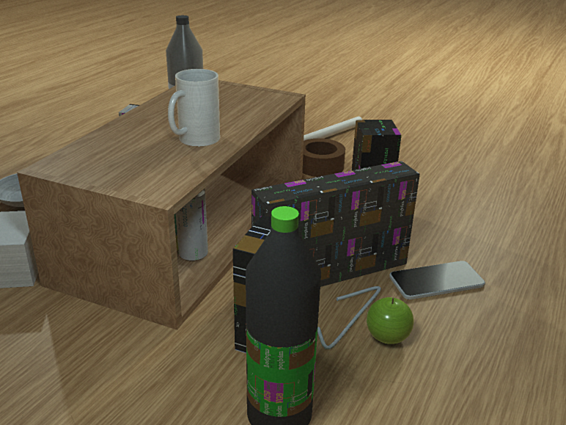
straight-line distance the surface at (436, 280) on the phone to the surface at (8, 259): 73 cm.
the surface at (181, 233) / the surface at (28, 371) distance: 33 cm.
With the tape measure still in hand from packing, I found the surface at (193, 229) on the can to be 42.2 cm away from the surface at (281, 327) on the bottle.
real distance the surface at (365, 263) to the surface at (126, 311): 42.7 cm.
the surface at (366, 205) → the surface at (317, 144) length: 51.1 cm.
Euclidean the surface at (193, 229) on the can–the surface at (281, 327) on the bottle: 42.2 cm.
